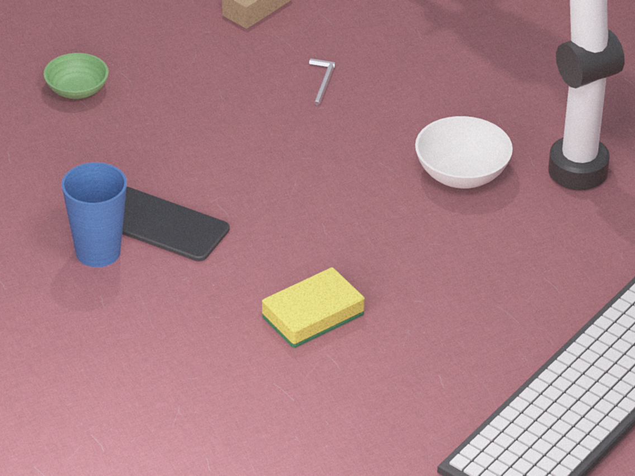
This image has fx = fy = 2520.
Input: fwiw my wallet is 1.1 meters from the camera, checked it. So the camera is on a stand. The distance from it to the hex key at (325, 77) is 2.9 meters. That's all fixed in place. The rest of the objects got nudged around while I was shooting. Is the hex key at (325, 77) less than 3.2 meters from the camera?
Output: Yes.
